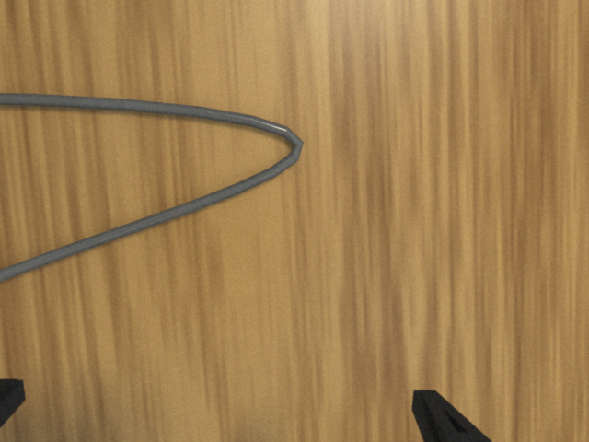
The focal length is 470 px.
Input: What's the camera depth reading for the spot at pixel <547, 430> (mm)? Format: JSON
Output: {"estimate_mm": 203}
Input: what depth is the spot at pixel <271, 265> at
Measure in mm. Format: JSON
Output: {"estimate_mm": 181}
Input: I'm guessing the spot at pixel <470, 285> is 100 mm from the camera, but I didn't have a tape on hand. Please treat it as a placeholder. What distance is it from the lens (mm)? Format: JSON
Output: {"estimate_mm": 192}
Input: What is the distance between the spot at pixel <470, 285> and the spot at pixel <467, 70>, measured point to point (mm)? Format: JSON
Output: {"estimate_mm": 85}
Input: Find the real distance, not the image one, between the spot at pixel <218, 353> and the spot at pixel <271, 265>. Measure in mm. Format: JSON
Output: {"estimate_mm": 39}
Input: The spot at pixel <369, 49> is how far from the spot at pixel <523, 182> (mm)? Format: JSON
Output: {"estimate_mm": 82}
